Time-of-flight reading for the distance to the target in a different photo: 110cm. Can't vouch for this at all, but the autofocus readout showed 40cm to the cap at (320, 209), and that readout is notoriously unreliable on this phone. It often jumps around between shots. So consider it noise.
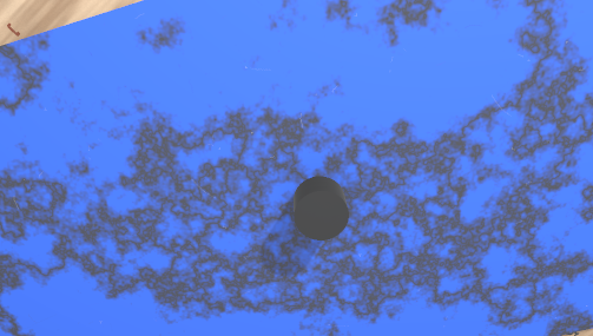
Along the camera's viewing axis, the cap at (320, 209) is 33cm out.
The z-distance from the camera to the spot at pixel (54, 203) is 35cm.
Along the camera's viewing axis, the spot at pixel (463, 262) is 37cm out.
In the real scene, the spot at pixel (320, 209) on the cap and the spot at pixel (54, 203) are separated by 18cm, point to point.
